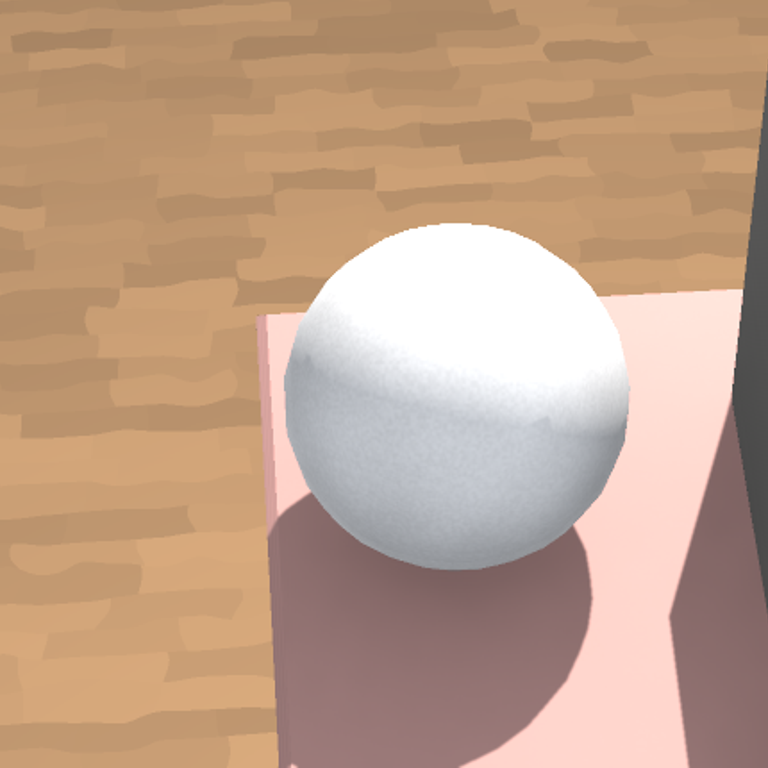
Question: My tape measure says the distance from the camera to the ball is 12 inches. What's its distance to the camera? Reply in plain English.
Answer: Using the given value, 12 inches.

